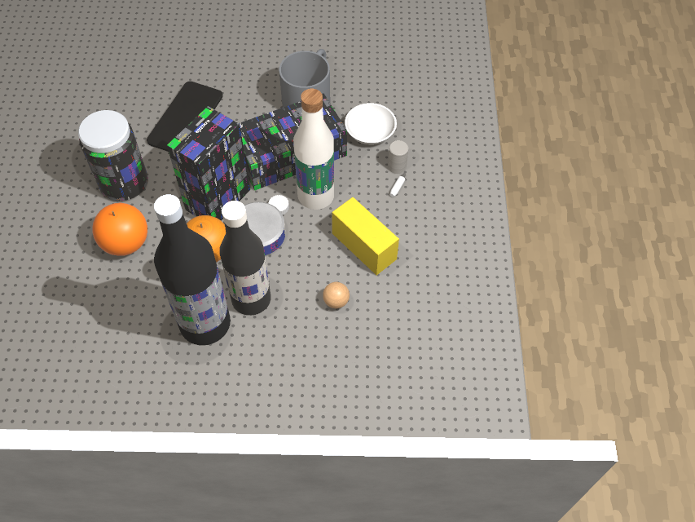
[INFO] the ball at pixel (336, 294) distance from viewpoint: 116.4 cm
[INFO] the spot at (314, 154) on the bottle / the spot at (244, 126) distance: 18.2 cm
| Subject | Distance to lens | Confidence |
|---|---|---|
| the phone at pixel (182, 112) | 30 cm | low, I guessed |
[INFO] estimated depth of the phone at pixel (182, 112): 138.1 cm
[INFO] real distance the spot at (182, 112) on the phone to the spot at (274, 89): 16.9 cm
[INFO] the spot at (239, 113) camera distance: 139.2 cm
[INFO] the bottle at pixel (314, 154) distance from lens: 116.8 cm
